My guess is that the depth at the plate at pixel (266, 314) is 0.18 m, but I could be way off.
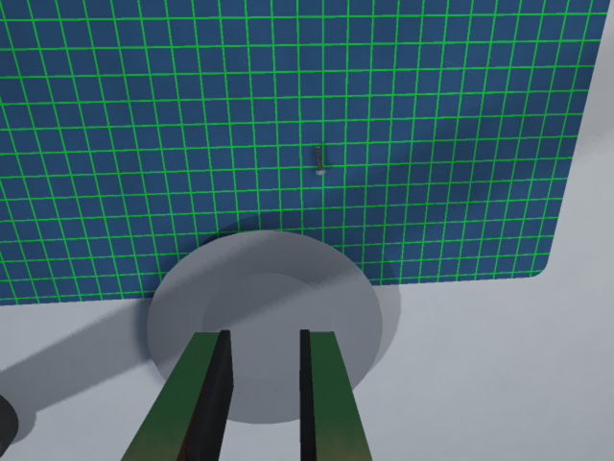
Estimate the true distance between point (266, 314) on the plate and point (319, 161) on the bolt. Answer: 0.136 m
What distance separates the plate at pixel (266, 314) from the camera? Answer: 0.343 m
